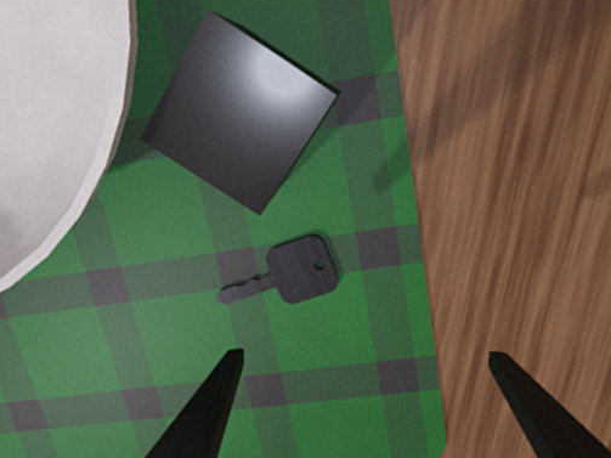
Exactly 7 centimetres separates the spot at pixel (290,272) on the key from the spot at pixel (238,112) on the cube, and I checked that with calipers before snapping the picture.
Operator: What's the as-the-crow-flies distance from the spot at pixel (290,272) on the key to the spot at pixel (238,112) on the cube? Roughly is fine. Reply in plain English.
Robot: Measured in 3D, the distance from the spot at pixel (290,272) on the key to the spot at pixel (238,112) on the cube is 7 centimetres.
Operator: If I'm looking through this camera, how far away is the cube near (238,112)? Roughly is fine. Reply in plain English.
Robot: In camera coordinates, the cube near (238,112) has a depth of 14 centimetres.
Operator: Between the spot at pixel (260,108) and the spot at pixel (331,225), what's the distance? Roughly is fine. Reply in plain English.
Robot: In the real scene, the spot at pixel (260,108) and the spot at pixel (331,225) are separated by 6 centimetres, point to point.
